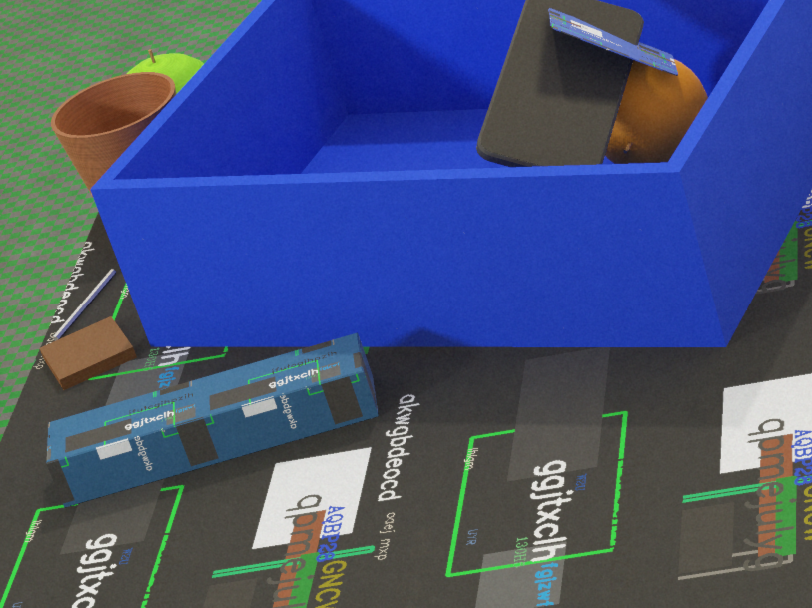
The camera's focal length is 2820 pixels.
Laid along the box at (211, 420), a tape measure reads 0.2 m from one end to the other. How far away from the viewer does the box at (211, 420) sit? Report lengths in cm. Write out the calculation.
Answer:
Real size = 20.0 cm, as given
Endpoints: (48, 467), (371, 373)
Size in pixels = sqrt((371 - 48)^2 + (467 - 373)^2) = 336 px
Distance = focal length * real size / size in pixels = 2820 * 20.0 / 336 = 167.9 cm
